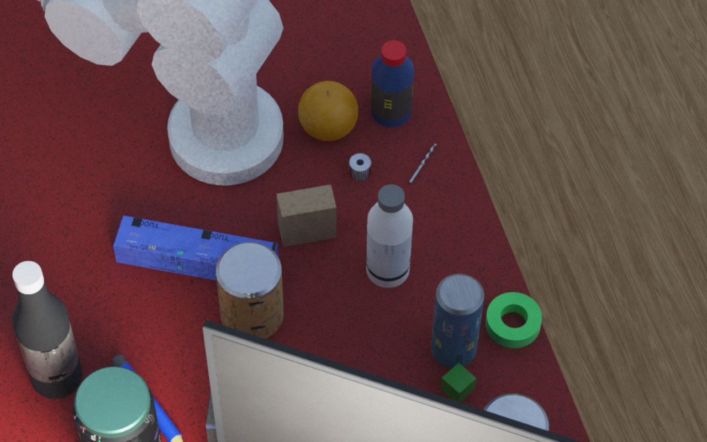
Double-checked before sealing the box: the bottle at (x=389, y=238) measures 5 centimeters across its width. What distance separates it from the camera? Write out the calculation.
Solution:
Physical size = 5.0 cm (as stated)
Endpoints: (367, 235), (411, 236)
Size in the image = √((411 - 367)² + (236 - 235)²) = 44 px
Focal length ≈ 1780 px
Depth = focal length × physical size / size in the image = 1780 × 5.0 / 44 = 202.3 cm
